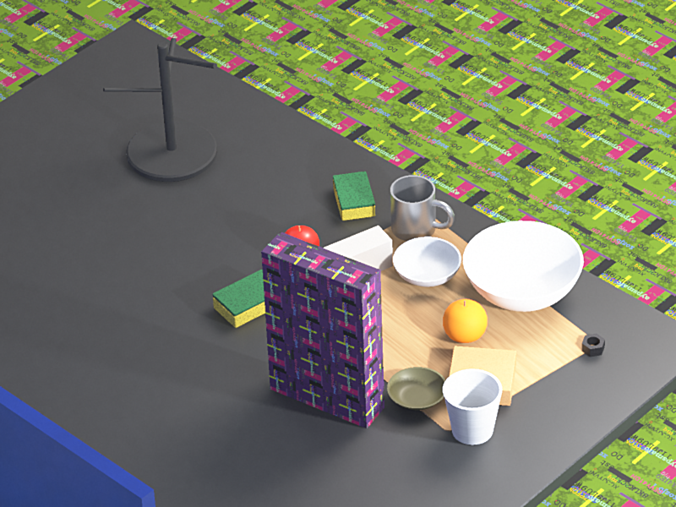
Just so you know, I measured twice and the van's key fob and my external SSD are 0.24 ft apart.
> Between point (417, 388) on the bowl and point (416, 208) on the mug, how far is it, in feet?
1.2
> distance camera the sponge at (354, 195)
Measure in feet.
15.5
